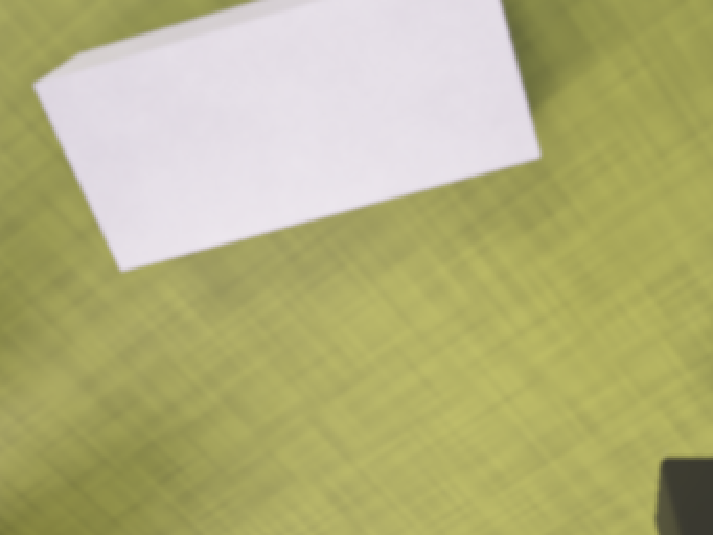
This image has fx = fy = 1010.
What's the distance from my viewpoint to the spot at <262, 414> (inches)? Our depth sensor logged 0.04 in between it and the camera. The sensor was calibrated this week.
Roughly 5.9 in. The 0.04 in figure must have the wrong number or unit.
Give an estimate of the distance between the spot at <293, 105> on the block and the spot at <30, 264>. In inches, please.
approx. 2 in
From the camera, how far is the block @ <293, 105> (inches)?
approx. 4.5 in
